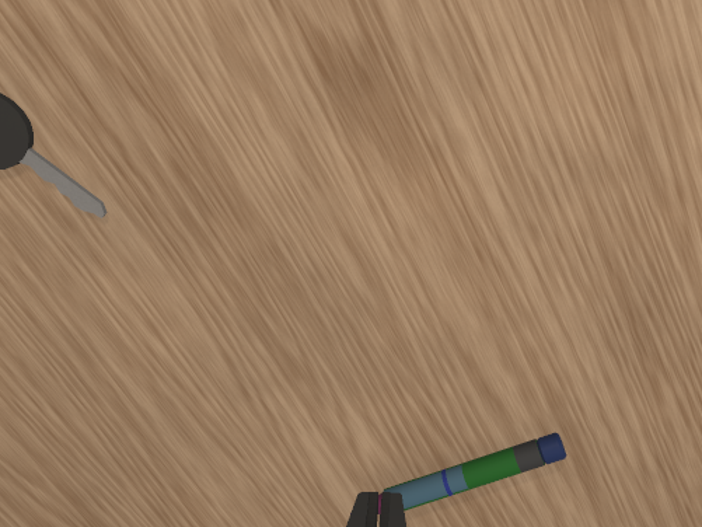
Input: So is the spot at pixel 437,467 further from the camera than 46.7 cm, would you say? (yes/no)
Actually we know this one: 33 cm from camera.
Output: no
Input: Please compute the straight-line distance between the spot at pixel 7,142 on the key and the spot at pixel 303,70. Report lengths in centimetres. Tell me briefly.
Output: 12.4 cm
